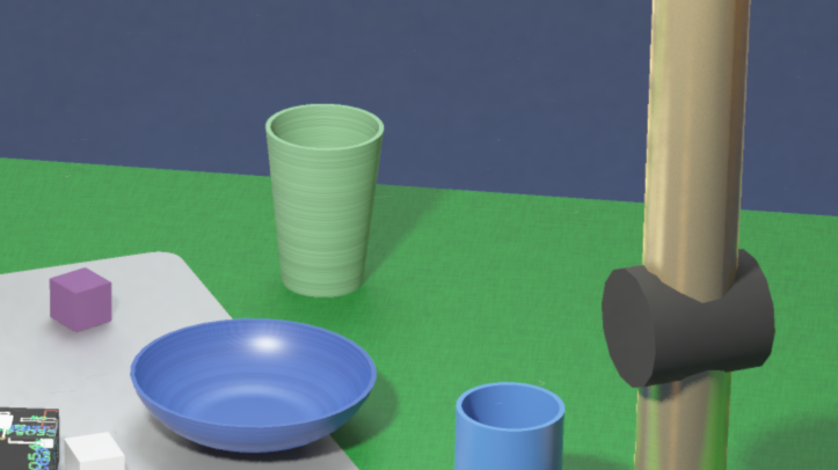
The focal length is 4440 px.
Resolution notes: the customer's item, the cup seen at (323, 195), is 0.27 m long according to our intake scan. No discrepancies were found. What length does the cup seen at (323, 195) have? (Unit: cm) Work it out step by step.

Physical size ≈ 27.0 cm (from the question)
There's nothing to calculate: the length is 27.0 cm.
